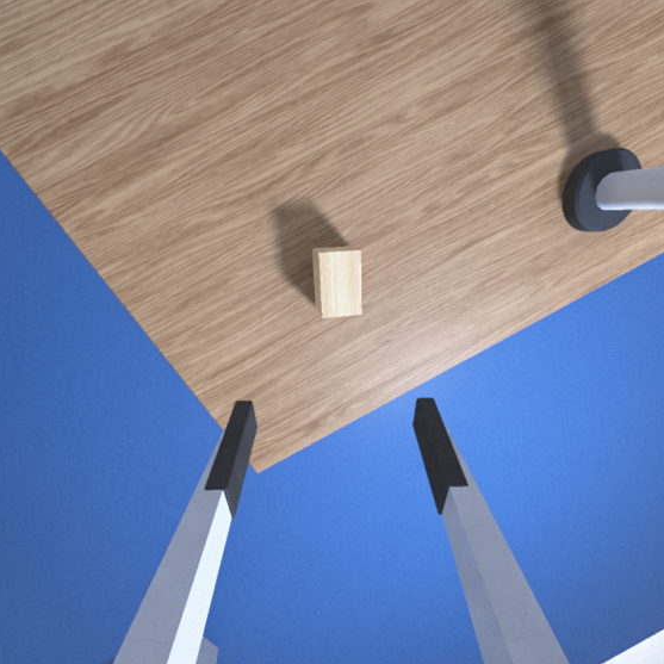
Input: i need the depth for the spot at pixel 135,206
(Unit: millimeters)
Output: 305 millimetres
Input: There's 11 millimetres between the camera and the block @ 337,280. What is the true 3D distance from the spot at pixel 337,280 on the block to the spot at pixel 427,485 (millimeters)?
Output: 1803 millimetres
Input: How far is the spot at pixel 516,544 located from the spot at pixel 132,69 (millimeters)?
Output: 2801 millimetres
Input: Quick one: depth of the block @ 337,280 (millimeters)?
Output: I think there's been a mix-up: it looks like 319 millimetres, not 11 millimetres.
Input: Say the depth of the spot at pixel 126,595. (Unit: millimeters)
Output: 1642 millimetres
